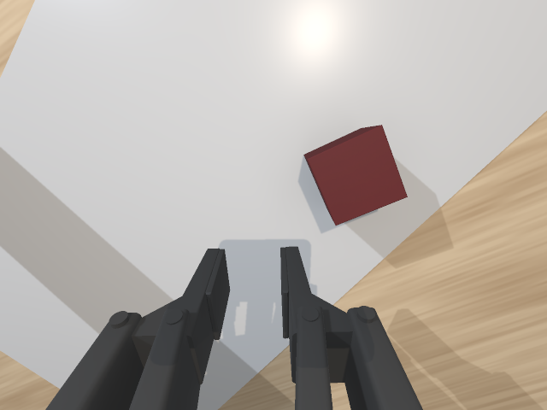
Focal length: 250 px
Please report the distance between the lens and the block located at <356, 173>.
0.114 m.
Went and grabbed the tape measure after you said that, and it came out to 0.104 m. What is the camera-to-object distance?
0.104 m.
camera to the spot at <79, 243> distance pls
0.159 m.
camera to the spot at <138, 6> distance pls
0.122 m.
